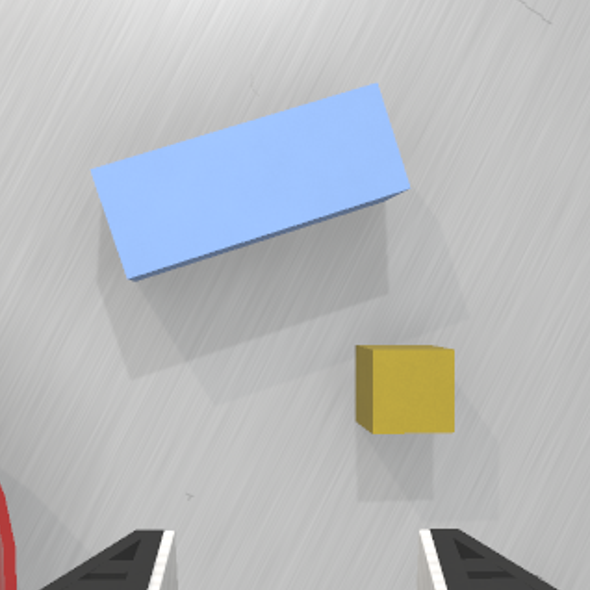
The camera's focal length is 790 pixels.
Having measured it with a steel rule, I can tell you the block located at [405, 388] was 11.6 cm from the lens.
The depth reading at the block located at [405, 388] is 11.6 cm.
